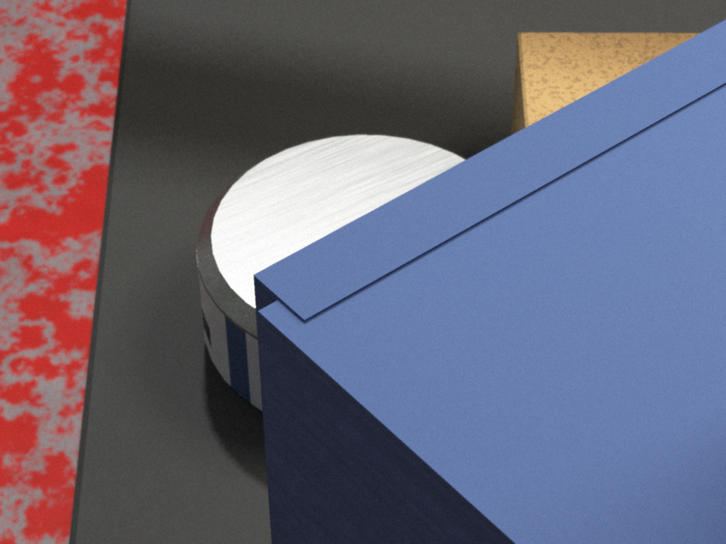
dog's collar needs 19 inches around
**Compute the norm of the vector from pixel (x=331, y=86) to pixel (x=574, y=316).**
About 12 inches.

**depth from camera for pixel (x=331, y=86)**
About 21 inches.

